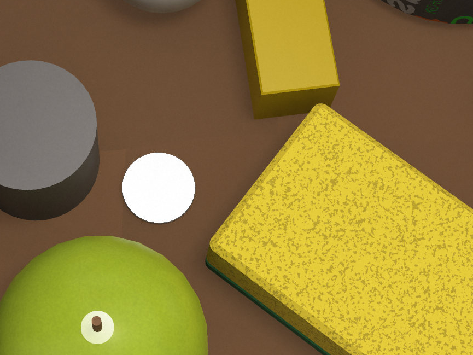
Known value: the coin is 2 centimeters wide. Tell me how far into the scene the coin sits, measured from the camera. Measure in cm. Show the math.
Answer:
Physical size: about 2.0 cm (from the question)
Endpoints: (122, 185), (195, 191)
Size in the image = sqrt((195 - 122)^2 + (191 - 185)^2) = 73 px
Focal length: about 1310 px
Depth = focal length * physical size / size in the image = 1310 * 2.0 / 73 = 35.9 cm
